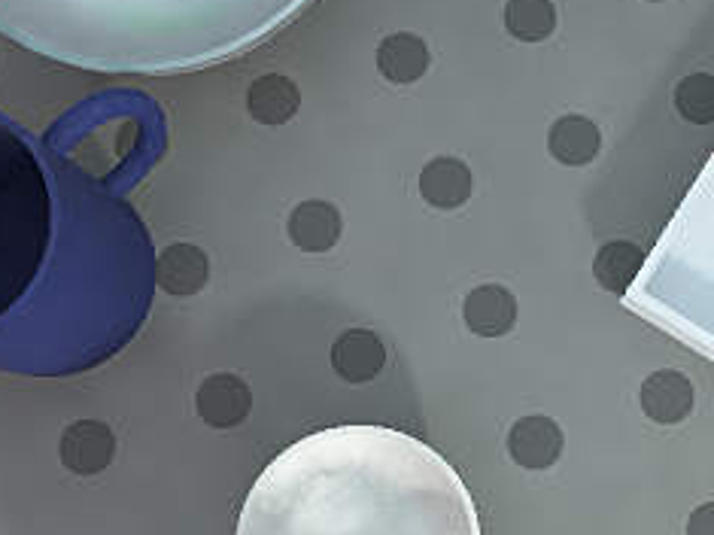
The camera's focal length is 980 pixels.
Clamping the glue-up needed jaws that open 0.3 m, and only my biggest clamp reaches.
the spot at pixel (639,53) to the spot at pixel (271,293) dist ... 0.18 m
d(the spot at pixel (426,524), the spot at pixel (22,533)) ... 0.16 m
